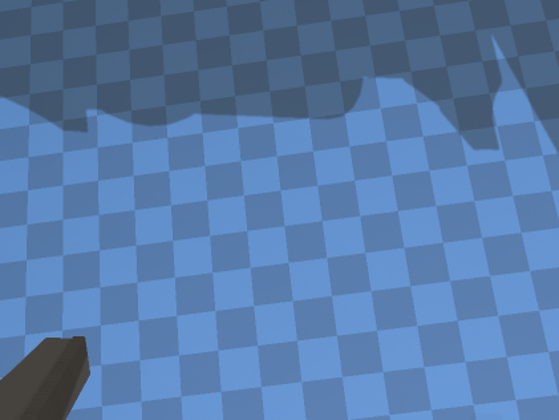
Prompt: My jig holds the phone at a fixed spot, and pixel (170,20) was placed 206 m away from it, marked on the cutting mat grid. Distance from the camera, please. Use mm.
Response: That 206 m doesn't fit this picture. I'd estimate 206 millimeters.

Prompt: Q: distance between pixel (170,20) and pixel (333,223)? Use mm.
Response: About 83 millimeters

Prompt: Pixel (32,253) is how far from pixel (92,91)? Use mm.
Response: About 52 millimeters

